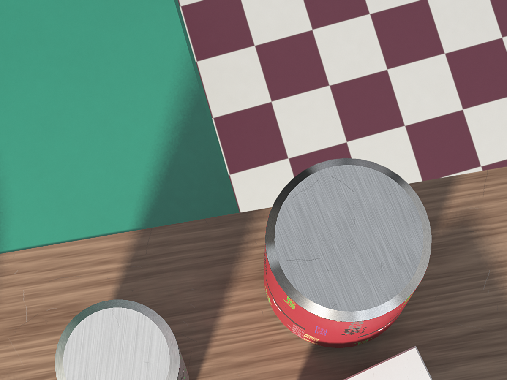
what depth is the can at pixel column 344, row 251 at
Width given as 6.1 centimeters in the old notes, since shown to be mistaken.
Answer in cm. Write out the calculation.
Actual size ≈ 7.3 cm
Edge pixels: (272, 207), (411, 295)
Size in pixels = √((411 - 272)² + (295 - 207)²) = 165 px
Focal length ≈ 1730 px
Distance = focal length × actual size / size in pixels = 1730 × 7.3 / 165 = 76.5 cm
